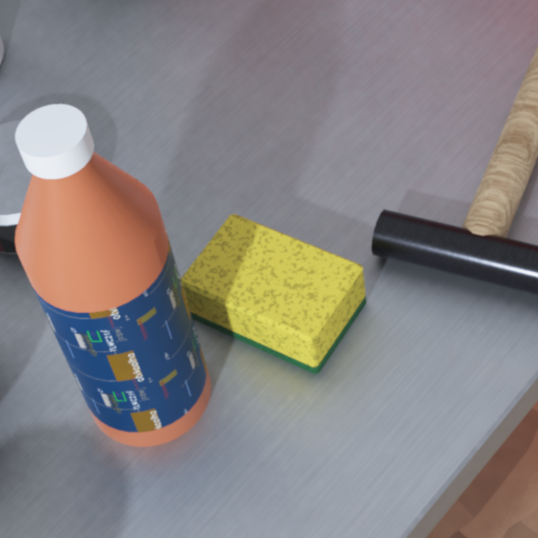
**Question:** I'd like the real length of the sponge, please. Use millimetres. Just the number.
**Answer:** 91

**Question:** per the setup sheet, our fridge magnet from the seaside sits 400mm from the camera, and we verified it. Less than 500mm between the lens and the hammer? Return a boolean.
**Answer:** false

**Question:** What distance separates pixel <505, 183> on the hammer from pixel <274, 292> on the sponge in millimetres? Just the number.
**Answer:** 146

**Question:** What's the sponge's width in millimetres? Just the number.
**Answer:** 63

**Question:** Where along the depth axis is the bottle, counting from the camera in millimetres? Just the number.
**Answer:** 537

